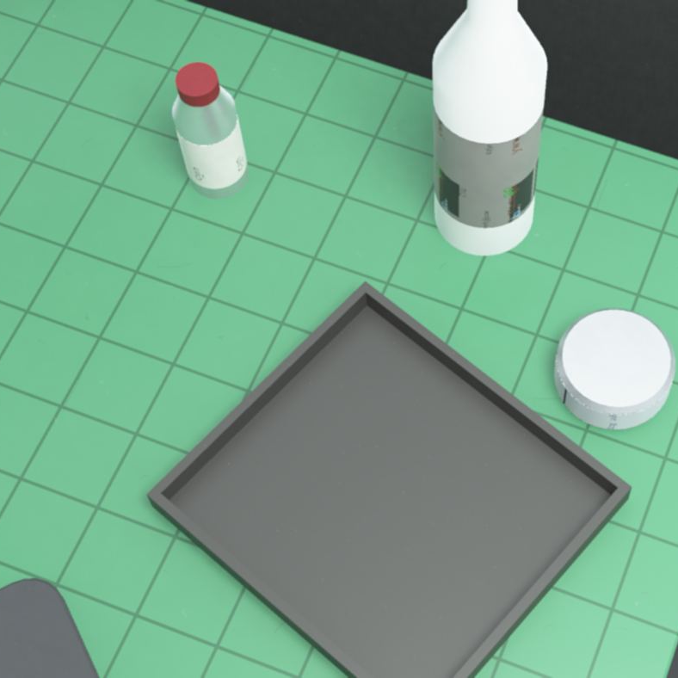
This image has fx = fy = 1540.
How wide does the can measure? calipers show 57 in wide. That 57 in doesn't fit this picture. I'd estimate 3.3 in.
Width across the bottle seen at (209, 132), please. 1.8 in
